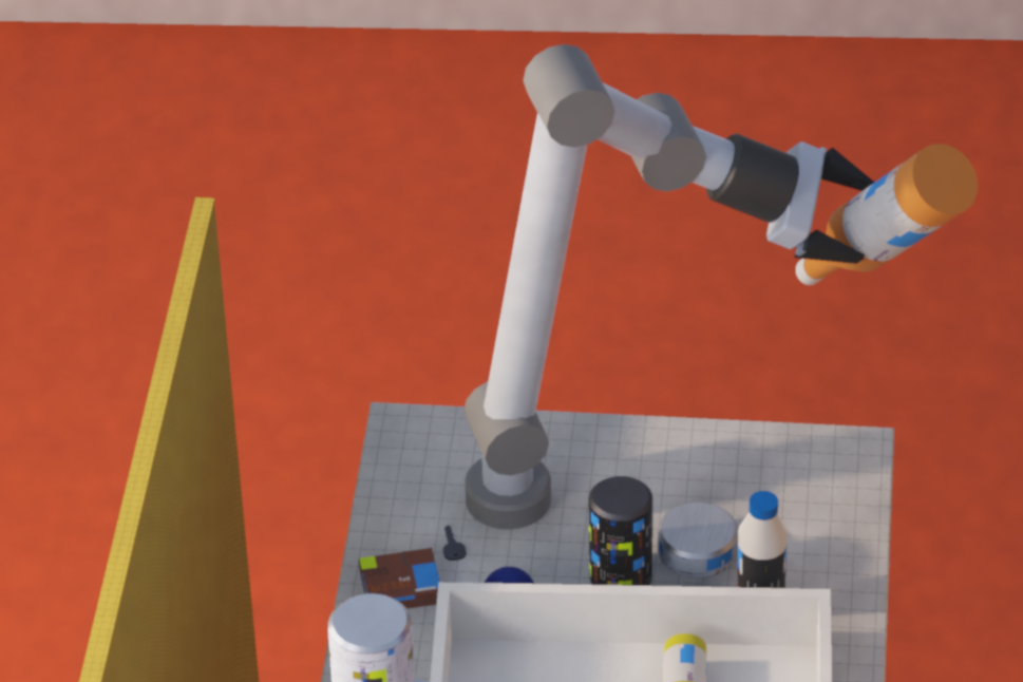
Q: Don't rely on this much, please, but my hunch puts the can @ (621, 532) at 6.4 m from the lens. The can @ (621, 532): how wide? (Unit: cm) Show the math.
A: Distance: about 412.2 cm
Opposite edges: (589, 531), (651, 531)
Size in the image = 651 - 589 = 62 px
Focal length: about 4010 px
Actual size = distance * size in the image / focal length = 412.2 * 62 / 4010 = 6.4 cm
